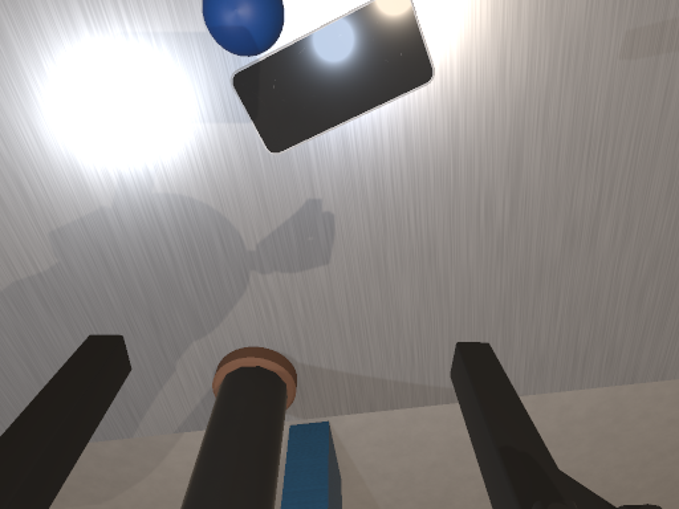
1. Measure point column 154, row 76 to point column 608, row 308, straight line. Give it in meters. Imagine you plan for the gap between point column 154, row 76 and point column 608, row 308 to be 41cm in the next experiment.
0.473
